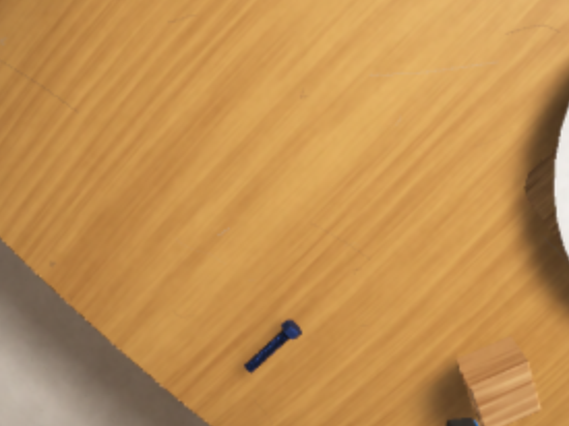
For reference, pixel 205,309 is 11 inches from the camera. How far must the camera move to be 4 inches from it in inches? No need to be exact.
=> That comes to 7 inches.
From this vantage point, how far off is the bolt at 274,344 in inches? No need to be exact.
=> That's 11 inches.
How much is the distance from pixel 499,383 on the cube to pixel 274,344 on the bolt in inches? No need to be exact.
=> 4 inches
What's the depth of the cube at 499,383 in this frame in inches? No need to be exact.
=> 10 inches.
